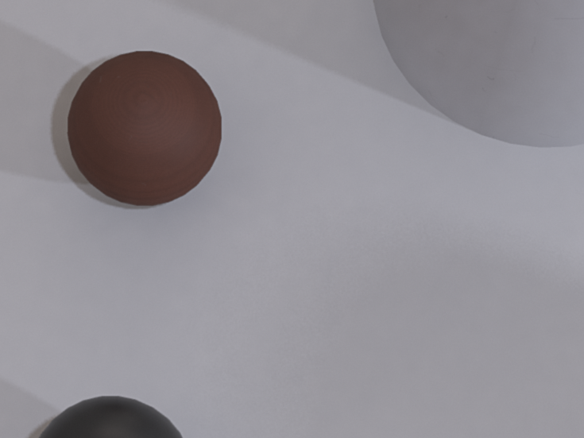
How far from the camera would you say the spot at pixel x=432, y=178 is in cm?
65.7
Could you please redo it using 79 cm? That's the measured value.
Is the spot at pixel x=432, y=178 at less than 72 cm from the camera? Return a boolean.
False
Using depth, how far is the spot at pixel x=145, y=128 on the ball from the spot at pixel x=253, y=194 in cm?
5.7
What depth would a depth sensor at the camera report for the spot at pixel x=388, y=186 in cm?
78.9
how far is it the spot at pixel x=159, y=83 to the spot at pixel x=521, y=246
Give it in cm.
12.8
